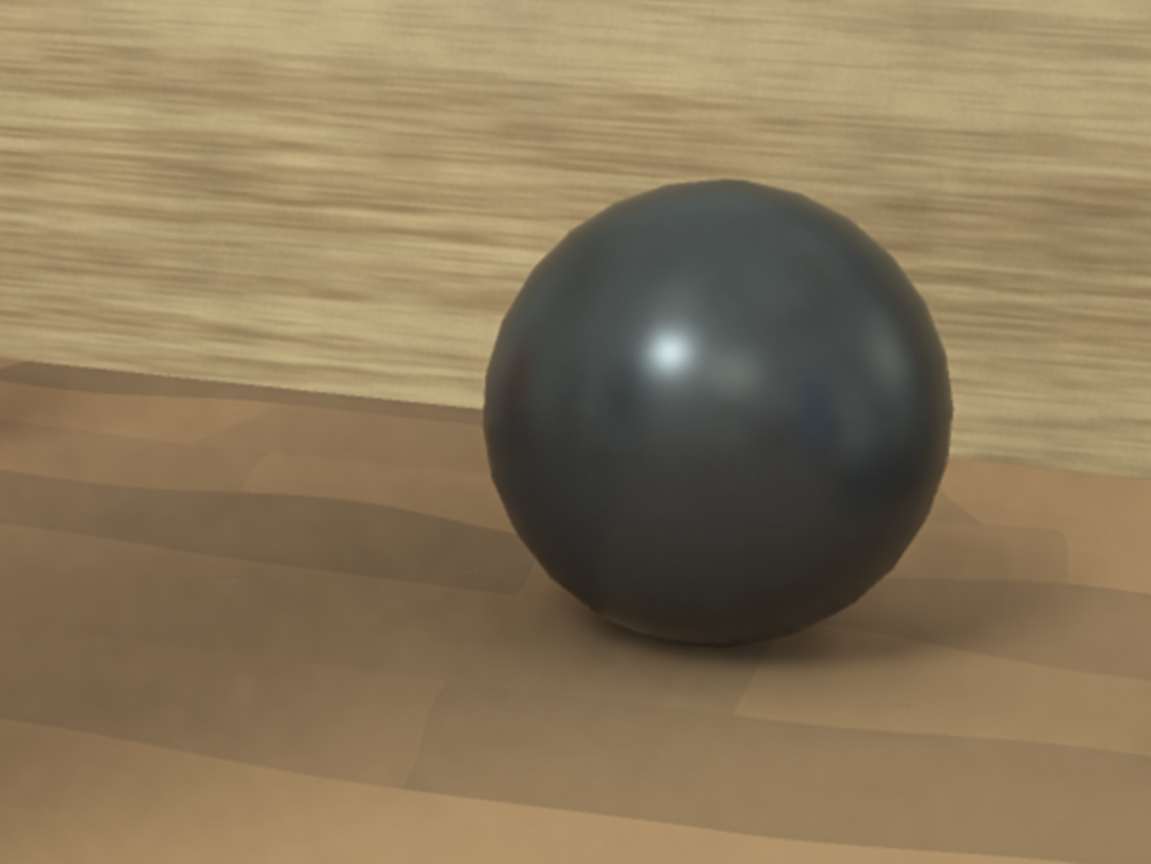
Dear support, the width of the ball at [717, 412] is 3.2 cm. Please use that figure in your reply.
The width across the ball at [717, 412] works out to 3.2 cm.
